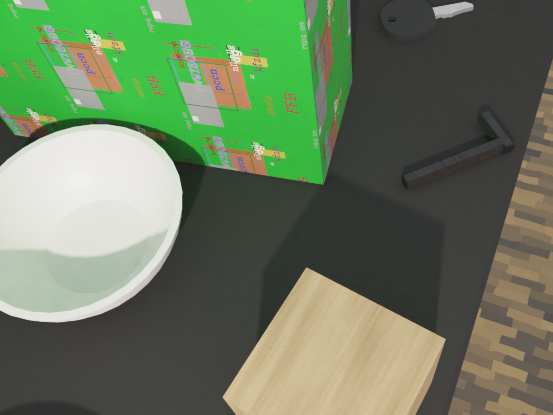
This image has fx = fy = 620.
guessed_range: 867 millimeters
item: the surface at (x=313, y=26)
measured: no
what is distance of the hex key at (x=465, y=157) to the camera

253 millimeters.

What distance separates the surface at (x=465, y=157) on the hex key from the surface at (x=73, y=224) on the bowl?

166 millimeters.

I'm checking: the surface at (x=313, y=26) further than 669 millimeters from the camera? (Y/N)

N.

